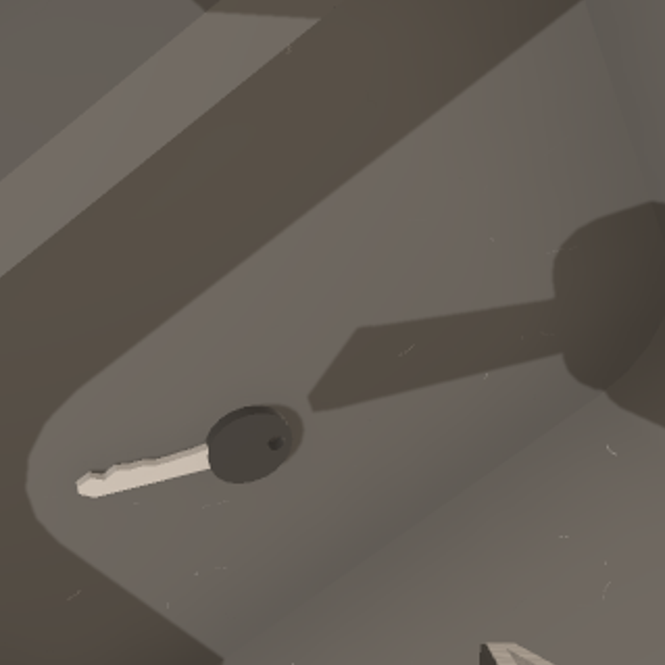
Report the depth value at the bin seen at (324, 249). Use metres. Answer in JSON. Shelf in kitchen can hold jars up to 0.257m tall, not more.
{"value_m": 0.18}
